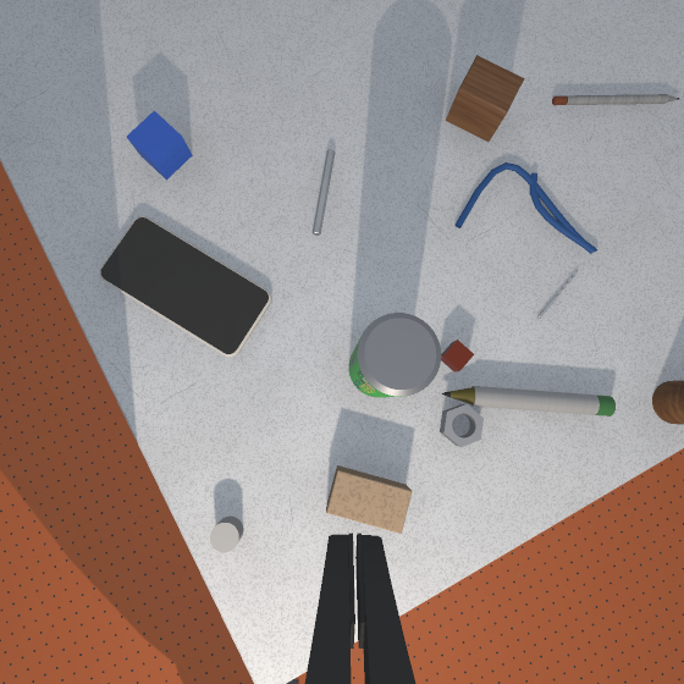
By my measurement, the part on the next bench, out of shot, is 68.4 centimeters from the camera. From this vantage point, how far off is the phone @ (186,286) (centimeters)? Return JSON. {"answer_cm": 42.5}
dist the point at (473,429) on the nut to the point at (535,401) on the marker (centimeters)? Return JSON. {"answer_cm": 5.9}
